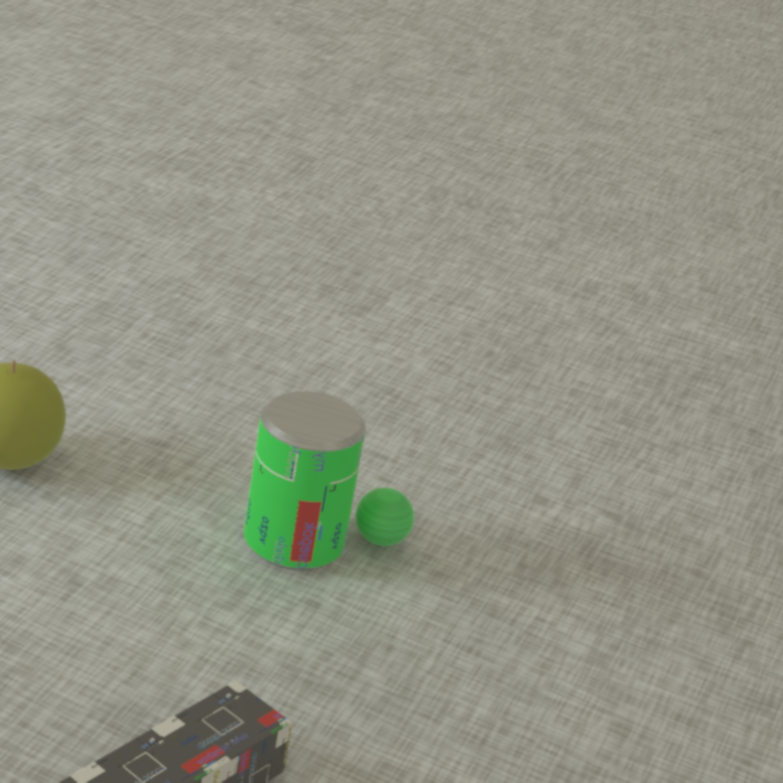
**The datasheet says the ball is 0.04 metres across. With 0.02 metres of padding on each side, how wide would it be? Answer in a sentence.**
It works out to 0.08 metres.

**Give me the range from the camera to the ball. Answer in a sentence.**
The camera is separated from the ball by 1.28 metres.

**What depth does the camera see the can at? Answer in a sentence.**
The camera sees the can at a depth of 1.23 metres.

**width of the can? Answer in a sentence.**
Width-wise, the can comes in at 0.07 metres.

